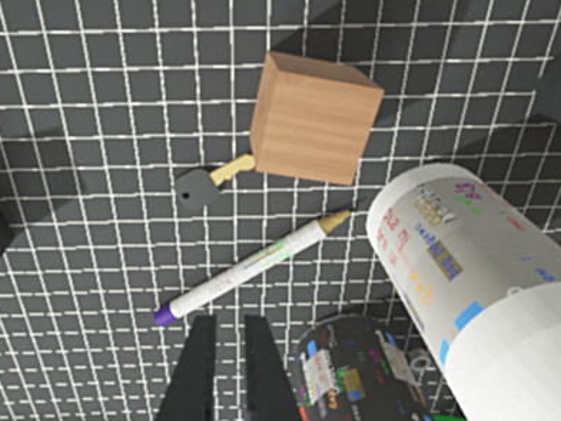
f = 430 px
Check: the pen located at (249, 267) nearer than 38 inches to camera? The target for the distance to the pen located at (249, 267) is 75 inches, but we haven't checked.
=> yep
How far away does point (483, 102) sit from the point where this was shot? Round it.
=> around 8 inches
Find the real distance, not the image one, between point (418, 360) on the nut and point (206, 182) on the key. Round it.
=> around 8 inches
